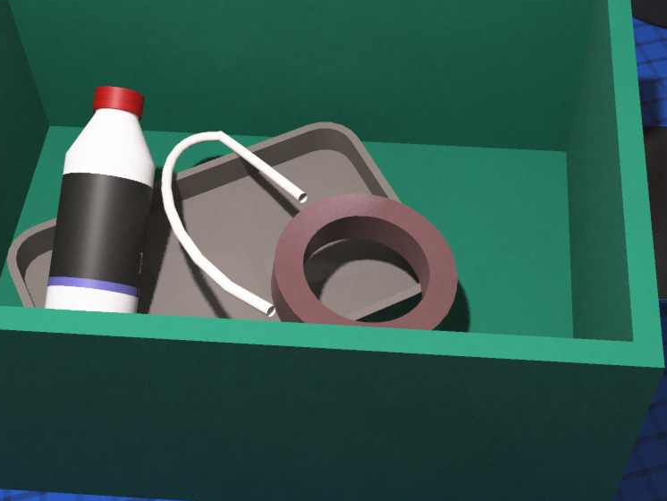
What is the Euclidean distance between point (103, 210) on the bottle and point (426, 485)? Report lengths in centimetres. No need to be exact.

25cm

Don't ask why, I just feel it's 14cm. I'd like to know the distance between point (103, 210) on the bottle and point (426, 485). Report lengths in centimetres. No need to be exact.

25cm

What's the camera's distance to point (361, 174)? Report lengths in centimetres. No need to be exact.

78cm

